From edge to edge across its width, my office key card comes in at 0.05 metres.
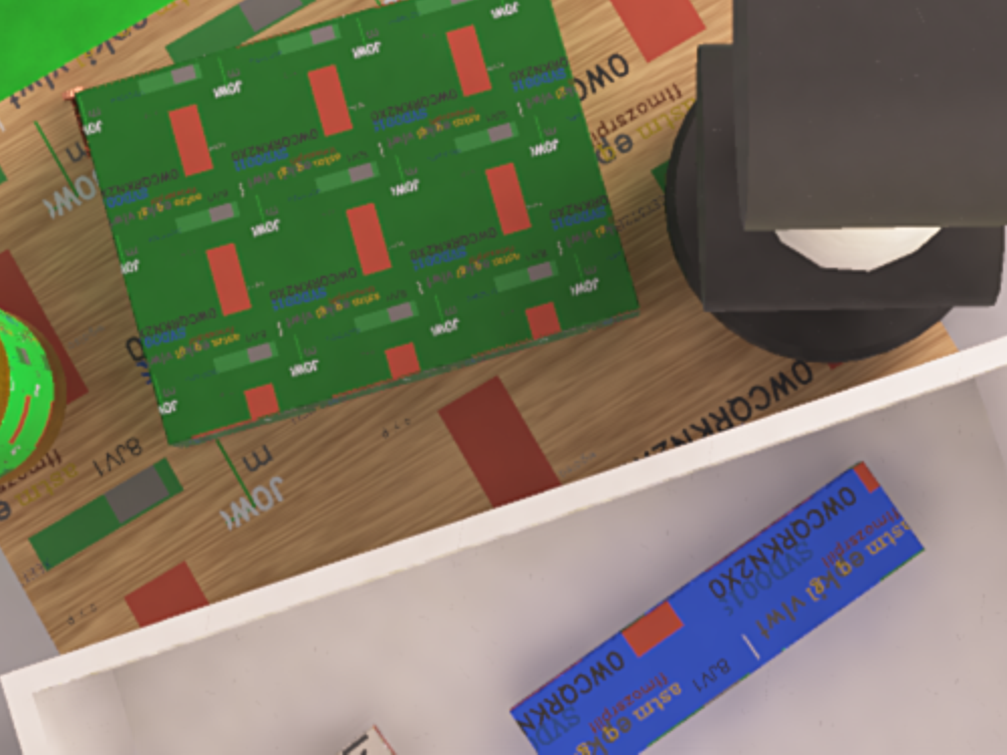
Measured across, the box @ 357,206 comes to 0.2 metres.
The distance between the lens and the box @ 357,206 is 1.48 metres.
